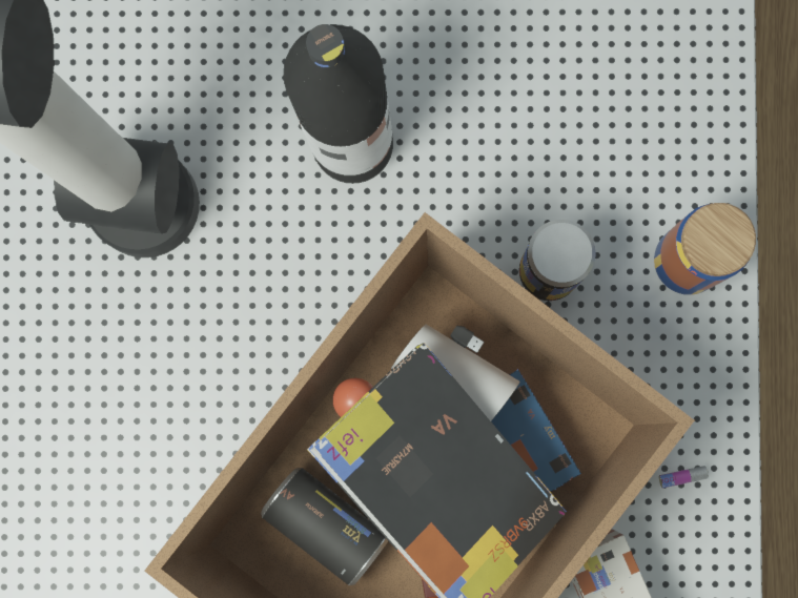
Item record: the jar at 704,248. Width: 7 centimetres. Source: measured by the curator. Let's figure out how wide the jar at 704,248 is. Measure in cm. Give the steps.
Physical size = 7.0 cm (as stated)
So the width is 7.0 cm.
